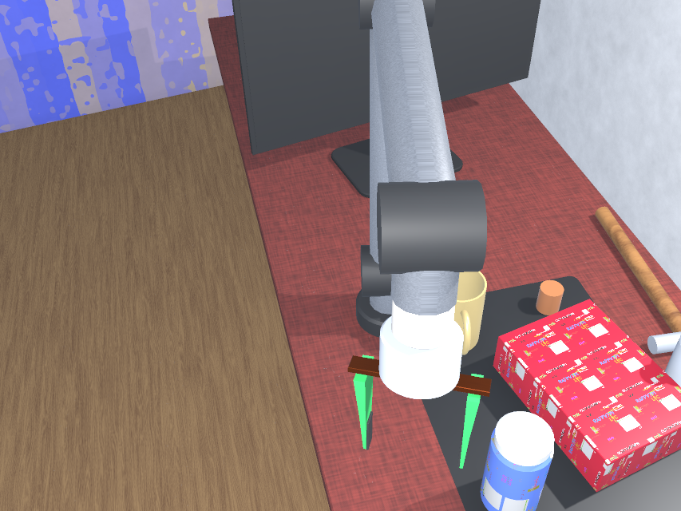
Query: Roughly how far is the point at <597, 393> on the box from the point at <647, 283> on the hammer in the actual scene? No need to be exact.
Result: Estimated: 11 inches.
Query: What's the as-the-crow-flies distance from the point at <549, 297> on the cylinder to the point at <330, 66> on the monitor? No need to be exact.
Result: Close to 20 inches.
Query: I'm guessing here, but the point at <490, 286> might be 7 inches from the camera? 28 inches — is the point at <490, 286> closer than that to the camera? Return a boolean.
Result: false
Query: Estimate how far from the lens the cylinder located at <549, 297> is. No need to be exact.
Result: 43 inches.
